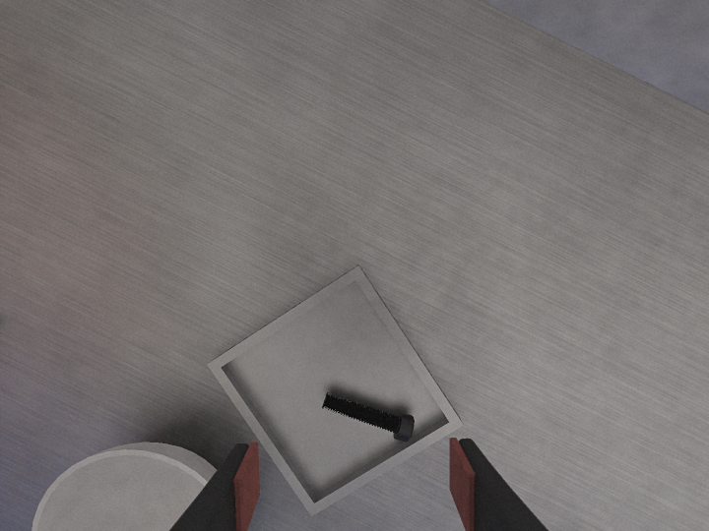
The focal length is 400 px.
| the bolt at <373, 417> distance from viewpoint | 0.232 m. |
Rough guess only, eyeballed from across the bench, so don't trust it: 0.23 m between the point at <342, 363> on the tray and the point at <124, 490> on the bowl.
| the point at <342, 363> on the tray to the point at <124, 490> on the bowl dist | 0.16 m. |
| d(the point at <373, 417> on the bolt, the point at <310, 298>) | 0.078 m. |
